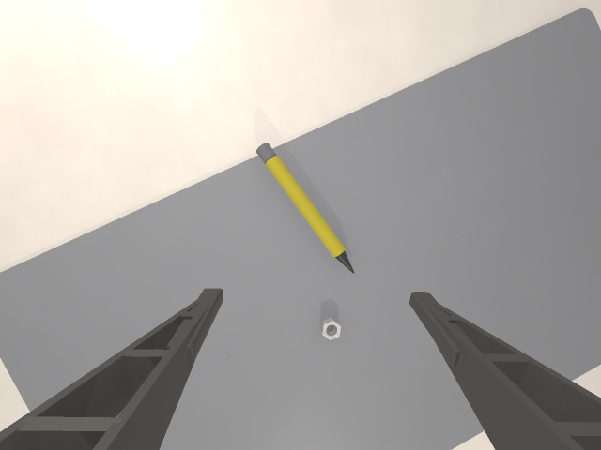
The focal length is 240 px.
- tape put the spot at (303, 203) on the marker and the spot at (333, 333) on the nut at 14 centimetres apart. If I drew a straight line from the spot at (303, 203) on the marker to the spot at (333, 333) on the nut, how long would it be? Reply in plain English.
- From what you told me, 14 centimetres.
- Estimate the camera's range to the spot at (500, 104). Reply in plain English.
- 27.2 centimetres.
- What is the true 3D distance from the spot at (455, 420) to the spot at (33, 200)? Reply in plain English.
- Straight line: 50.4 centimetres.
